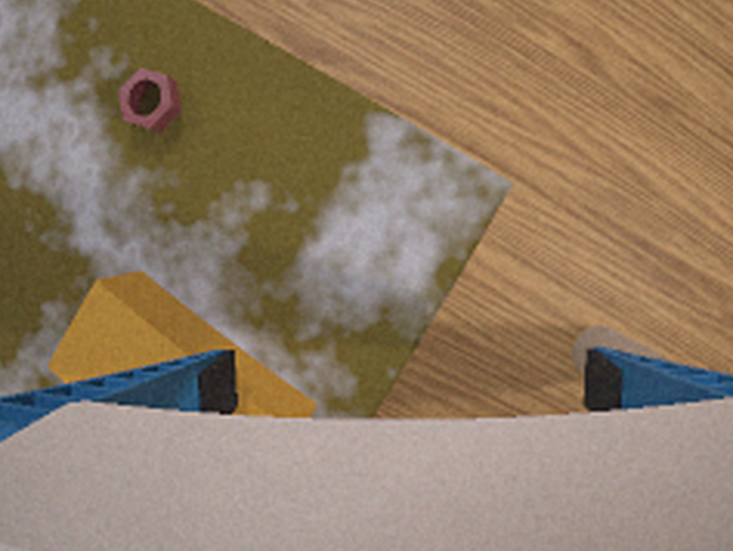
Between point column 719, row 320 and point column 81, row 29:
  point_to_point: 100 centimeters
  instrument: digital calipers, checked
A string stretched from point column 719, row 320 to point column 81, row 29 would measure 100 centimeters.
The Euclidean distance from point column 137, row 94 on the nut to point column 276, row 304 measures 8.5 centimeters.
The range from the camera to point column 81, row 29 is 19.5 centimeters.
